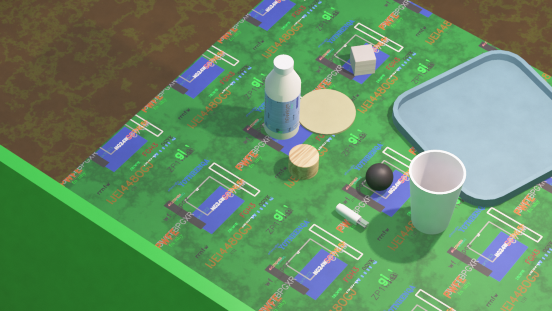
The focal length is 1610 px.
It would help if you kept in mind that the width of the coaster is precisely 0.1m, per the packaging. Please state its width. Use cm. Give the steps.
Real size = 10.0 cm (given)
Answer: 10.0 cm
